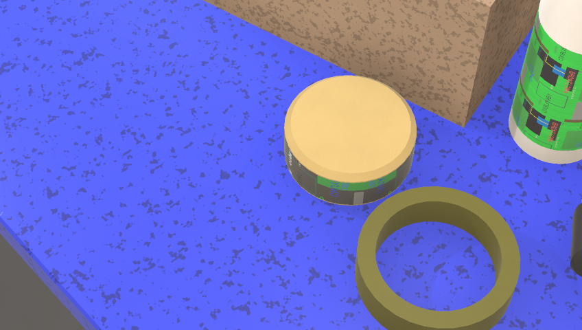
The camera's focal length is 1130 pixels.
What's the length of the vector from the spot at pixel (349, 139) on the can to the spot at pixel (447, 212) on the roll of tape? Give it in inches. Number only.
3

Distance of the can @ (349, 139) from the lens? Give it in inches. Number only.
28.1

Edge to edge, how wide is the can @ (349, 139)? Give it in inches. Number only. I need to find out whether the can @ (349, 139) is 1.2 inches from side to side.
3.3

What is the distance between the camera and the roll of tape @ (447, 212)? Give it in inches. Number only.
27.9

